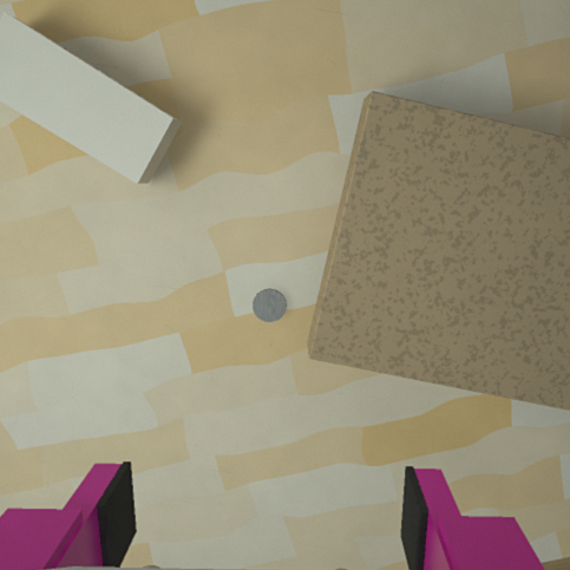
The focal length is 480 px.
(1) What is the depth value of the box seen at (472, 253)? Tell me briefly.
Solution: 31.3 cm or so.
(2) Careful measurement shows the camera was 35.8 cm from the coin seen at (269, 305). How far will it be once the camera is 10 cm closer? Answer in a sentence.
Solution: That would be 25.8 cm.
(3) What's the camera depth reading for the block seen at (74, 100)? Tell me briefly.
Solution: 30.5 cm.
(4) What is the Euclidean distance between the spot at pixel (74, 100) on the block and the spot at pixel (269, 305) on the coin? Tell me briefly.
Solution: Straight line: 18.6 cm.
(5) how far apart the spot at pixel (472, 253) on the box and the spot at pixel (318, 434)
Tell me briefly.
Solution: Straight line: 18.6 cm.
